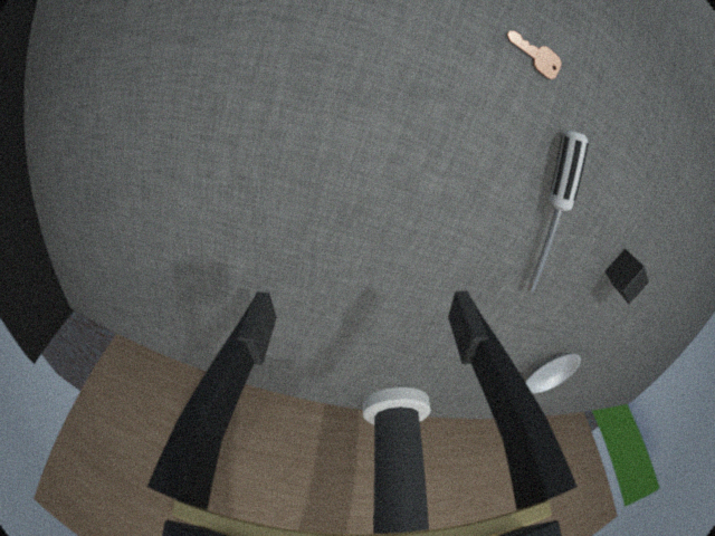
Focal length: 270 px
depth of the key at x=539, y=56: 11 centimeters
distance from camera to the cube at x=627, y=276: 17.7 centimeters
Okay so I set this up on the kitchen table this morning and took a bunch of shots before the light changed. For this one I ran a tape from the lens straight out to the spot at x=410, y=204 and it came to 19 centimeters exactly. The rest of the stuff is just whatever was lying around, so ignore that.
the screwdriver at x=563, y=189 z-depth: 15.5 centimeters
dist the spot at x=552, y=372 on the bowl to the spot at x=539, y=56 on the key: 39.8 centimeters
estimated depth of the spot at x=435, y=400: 35.2 centimeters
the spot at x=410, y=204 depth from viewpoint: 19 centimeters
